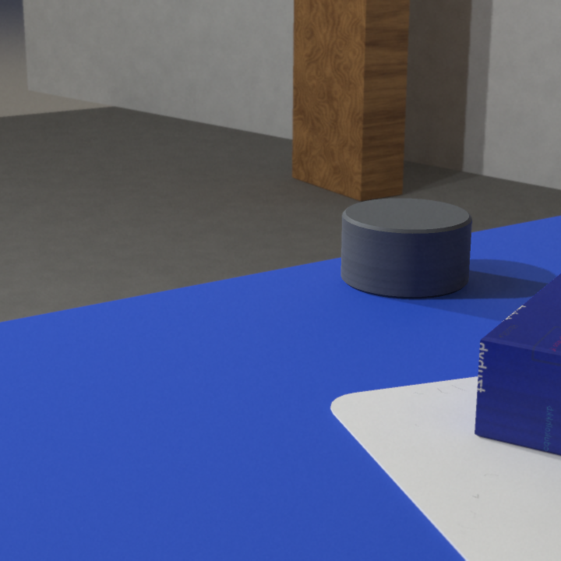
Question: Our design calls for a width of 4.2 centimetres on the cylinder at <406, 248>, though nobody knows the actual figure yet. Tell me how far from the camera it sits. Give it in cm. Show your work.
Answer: Actual span ~ 4.5 cm
Endpoints: (341, 244), (469, 252)
Span in the image = sqrt((469 - 341)**2 + (252 - 244)**2) = 128 px
Focal length ~ 1200 px
Distance from the camera = focal length * actual span / span in the image = 1200 * 4.5 / 128 = 42.2 cm
